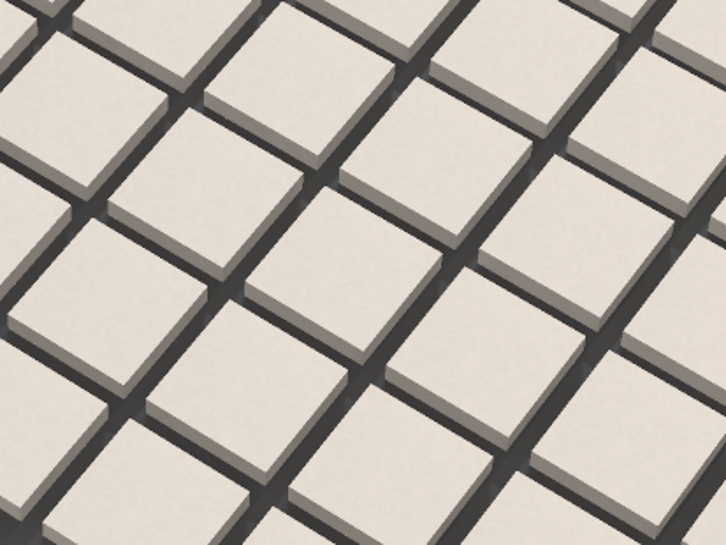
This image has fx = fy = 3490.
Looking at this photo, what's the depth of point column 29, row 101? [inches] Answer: 15.9
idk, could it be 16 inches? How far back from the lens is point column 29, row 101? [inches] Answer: 15.9
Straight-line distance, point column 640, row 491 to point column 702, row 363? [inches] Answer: 0.7
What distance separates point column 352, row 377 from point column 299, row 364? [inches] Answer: 0.3
